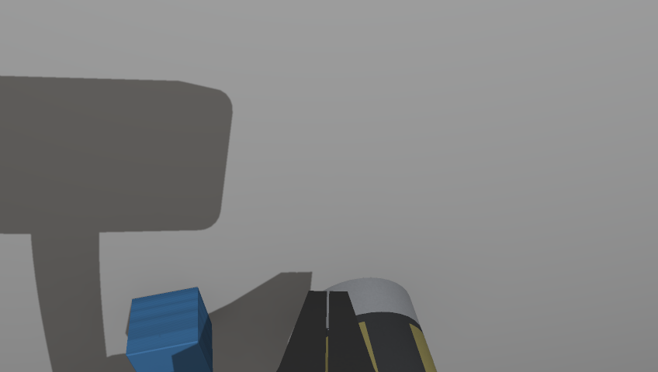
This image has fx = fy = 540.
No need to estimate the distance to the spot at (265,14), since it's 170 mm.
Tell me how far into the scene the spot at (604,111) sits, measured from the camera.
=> 222 mm.
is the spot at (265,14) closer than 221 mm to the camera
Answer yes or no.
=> Yes.
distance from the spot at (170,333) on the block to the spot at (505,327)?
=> 195 mm.
